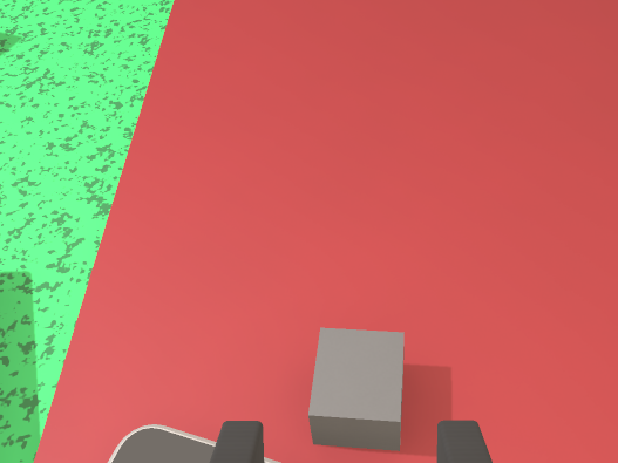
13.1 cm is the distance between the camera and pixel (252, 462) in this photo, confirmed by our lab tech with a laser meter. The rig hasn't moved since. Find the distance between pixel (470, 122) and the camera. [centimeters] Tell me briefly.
That's 30.7 cm.

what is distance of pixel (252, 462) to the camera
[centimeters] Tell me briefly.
13.1 cm, going by the figure you gave.

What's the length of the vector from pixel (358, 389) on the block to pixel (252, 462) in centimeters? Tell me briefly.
It comes to 7.9 cm.

